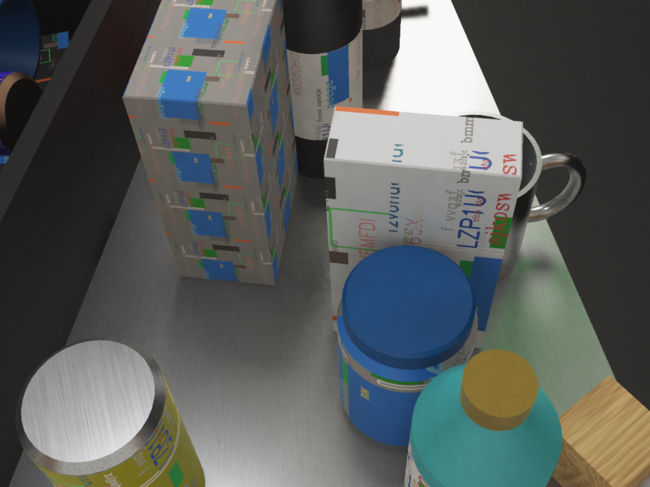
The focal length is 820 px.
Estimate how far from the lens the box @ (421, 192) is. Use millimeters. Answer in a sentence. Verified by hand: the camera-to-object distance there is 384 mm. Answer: The range from the camera to the box @ (421, 192) is 384 mm.
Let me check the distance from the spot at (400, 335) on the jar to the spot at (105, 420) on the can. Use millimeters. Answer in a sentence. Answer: Going straight from the spot at (400, 335) on the jar to the spot at (105, 420) on the can covers 137 mm.
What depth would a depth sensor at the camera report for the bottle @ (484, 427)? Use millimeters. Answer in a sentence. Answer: In camera coordinates, the bottle @ (484, 427) has a depth of 322 mm.
